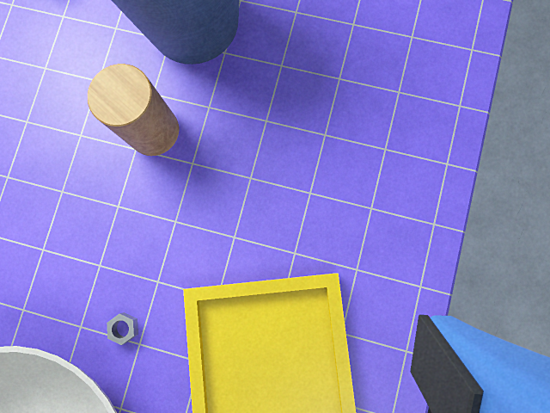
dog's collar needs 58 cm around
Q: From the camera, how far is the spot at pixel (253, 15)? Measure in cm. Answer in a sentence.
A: It's about 30.3 cm away.
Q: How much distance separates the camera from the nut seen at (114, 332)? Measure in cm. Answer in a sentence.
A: The depth is 27 cm.
